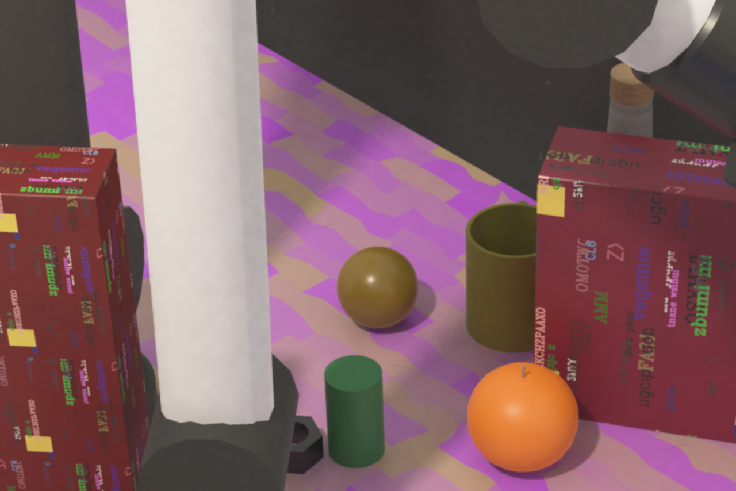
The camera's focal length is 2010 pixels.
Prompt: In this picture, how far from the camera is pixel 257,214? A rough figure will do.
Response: Somewhere near 111 cm.

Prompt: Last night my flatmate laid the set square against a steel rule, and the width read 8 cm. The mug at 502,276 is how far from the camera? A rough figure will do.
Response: It's about 145 cm away.

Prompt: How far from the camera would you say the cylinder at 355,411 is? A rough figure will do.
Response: 136 cm, roughly.

